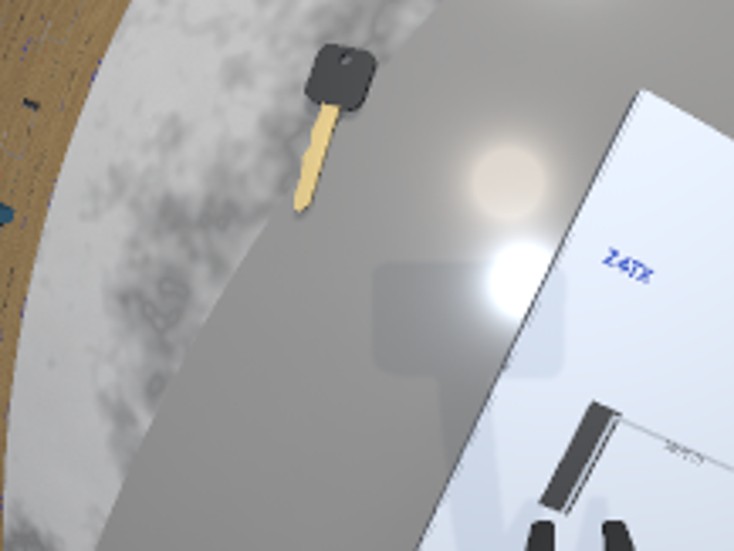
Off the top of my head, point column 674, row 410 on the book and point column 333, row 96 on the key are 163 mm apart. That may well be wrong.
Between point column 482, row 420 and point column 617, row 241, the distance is 65 mm.
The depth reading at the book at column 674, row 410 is 152 mm.
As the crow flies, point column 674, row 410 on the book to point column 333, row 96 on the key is 142 mm.
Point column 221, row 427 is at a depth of 196 mm.
